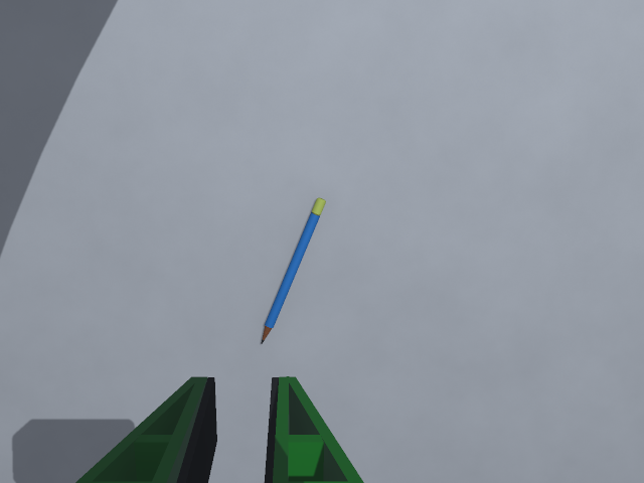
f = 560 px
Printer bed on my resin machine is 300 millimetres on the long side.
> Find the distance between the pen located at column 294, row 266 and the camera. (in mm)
roughly 403 millimetres
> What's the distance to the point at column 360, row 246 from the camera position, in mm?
roughly 410 millimetres
